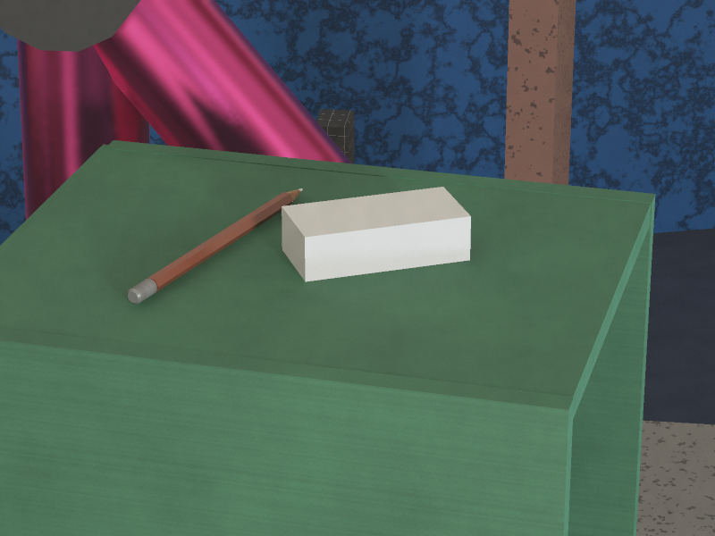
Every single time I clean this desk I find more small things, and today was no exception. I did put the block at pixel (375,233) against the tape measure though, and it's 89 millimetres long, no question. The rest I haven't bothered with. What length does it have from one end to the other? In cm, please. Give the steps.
True size = 8.9 cm (your figure)
There's nothing to calculate: the length is 8.9 cm.
